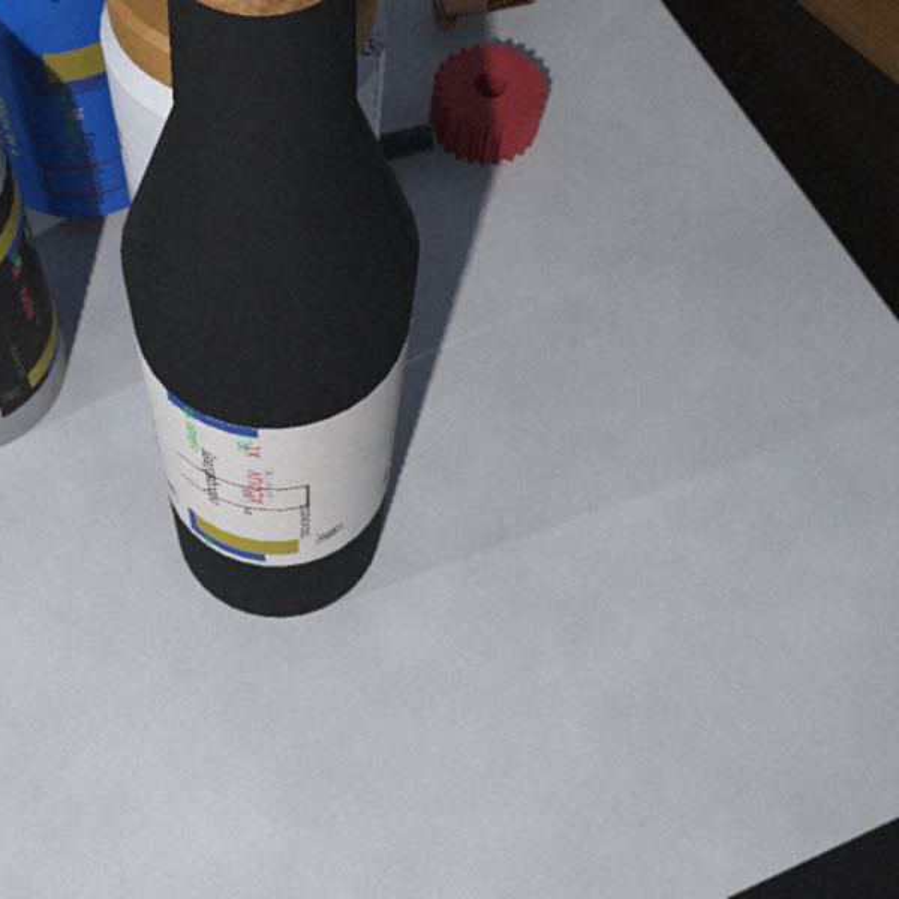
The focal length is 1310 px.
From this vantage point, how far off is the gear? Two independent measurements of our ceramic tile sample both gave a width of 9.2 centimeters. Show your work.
True span ≈ 3.7 cm
Endpoints: (431, 97), (541, 112)
Span in the image = √((541 − 431)² + (112 − 97)²) = 111 px
Depth = focal length × true span ÷ span in the image = 1310 × 3.7 ÷ 111 = 43.7 cm
